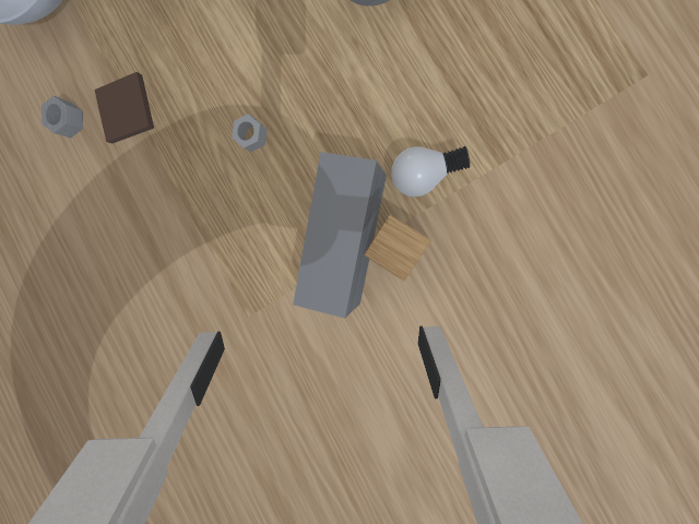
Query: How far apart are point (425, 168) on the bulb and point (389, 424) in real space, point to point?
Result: 8.6 inches
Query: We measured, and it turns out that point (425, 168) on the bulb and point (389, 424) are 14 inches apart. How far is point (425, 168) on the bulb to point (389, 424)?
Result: 14 inches
